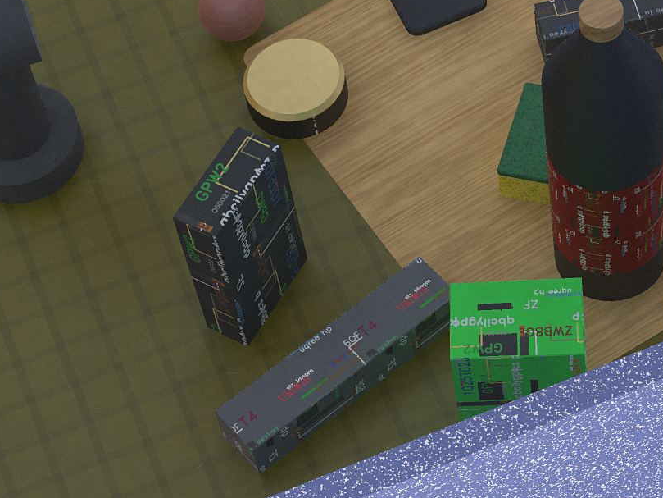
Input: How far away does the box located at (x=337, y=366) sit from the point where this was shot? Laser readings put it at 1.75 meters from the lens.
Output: 1.75 meters
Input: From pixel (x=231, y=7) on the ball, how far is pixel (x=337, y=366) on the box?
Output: 0.34 meters
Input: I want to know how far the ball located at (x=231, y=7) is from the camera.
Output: 1.92 meters
